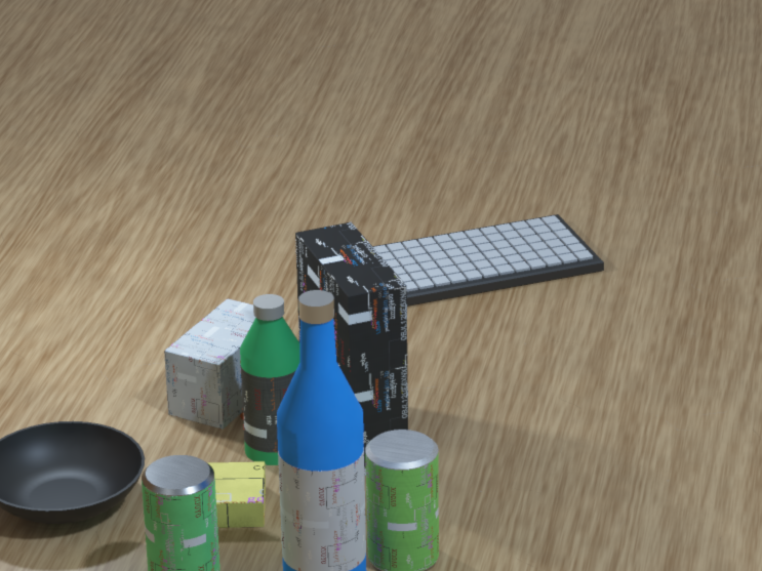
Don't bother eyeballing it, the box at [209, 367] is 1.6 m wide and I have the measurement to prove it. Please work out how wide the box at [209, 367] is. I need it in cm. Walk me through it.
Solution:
1.6 m can't be right, so I'll go by the picture.
Depth ≈ 252.7 cm
Endpoints: (164, 356), (240, 366)
Span in pixels = √((240 − 164)² + (366 − 356)²) = 77 px
Focal length ≈ 2490 px
True span = depth × span in pixels ÷ focal length = 252.7 × 77 ÷ 2490 = 7.8 cm
